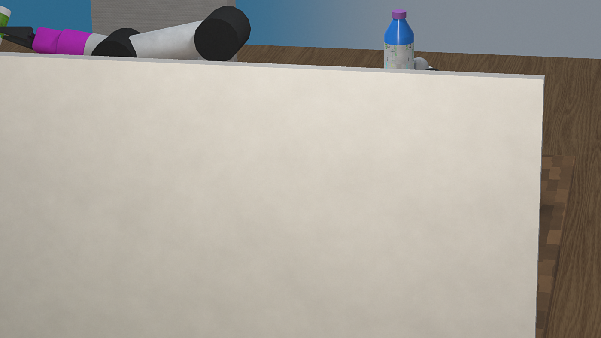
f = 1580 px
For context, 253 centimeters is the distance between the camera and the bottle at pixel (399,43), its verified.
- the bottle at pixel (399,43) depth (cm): 253
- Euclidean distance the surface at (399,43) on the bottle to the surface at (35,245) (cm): 85
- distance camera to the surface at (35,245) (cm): 189
